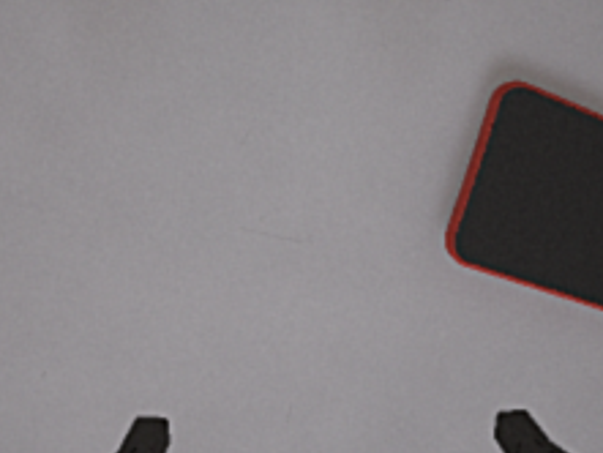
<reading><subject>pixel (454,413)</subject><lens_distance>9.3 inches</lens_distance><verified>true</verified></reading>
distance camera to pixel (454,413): 9.3 inches
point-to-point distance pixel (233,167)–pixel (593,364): 6.7 inches
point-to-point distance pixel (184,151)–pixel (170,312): 2.4 inches
